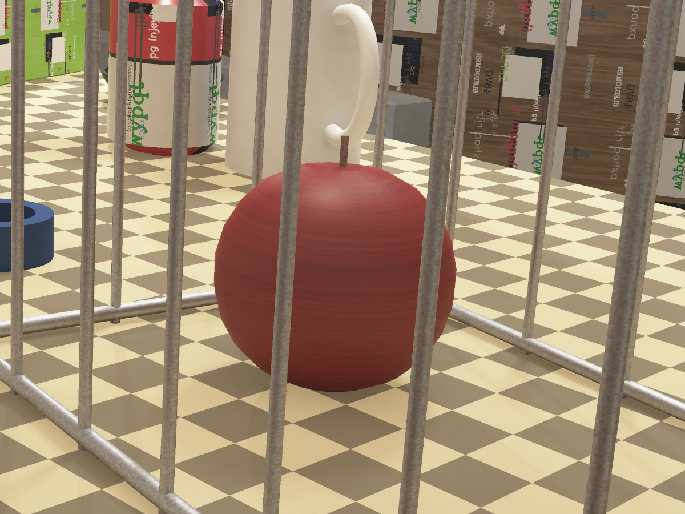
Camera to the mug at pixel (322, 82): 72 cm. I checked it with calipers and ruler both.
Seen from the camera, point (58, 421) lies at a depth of 39 cm.
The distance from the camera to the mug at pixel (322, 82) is 72 cm.
